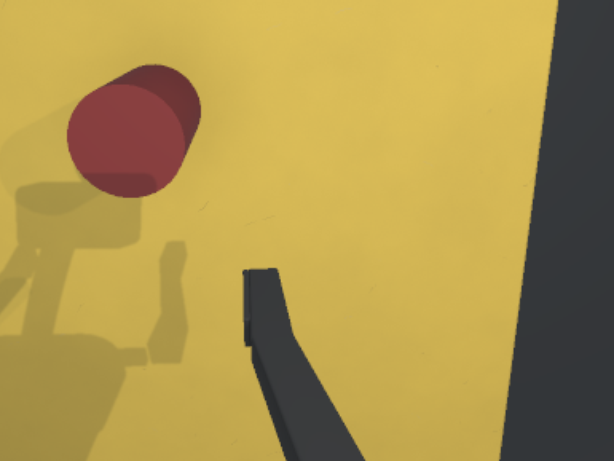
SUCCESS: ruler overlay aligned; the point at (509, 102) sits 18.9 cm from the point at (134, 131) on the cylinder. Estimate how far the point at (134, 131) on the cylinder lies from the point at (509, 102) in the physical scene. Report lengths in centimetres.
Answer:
18.9 cm
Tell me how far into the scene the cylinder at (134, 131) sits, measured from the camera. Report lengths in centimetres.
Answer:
17.3 cm
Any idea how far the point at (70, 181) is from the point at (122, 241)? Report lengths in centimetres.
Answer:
4.5 cm
